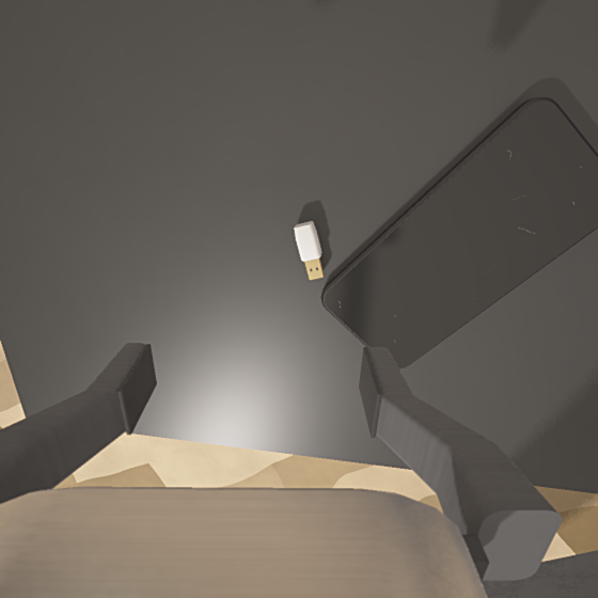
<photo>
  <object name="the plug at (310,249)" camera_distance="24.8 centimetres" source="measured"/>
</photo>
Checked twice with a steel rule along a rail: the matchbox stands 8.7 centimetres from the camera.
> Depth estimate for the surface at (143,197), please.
~26.3 centimetres
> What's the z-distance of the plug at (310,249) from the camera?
24.8 centimetres
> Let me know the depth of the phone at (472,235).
~23.3 centimetres
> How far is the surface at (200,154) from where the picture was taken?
~24.6 centimetres
